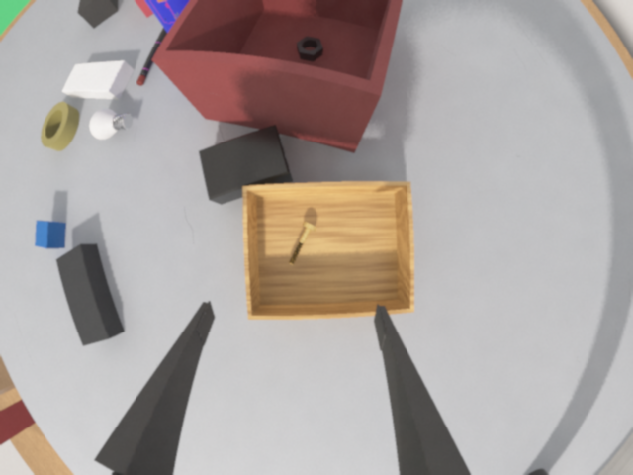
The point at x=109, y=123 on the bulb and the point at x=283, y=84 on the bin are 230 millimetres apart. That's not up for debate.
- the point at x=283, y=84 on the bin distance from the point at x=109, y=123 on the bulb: 230 millimetres.
